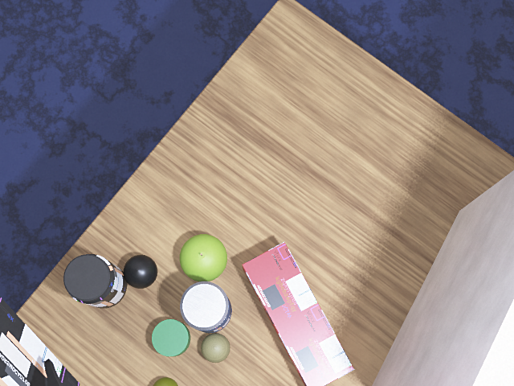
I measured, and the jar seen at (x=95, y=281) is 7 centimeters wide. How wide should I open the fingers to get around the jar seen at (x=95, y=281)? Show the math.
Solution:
Real size ≈ 7.0 cm (your figure)
So the width is 7.0 cm.
